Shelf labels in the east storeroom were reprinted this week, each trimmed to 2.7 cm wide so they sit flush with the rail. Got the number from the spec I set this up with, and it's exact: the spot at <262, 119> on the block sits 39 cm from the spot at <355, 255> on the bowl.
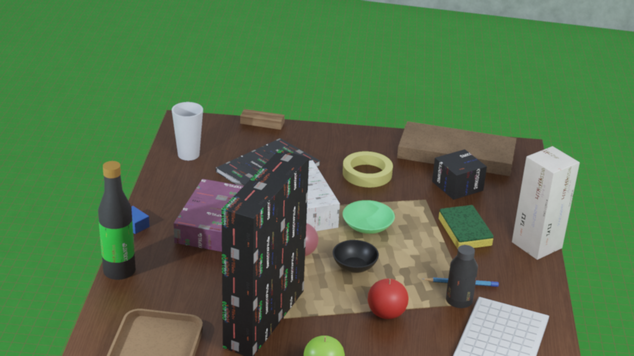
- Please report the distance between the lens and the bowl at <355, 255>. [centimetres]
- 150 cm
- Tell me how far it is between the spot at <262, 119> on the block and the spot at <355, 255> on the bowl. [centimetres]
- 39 cm
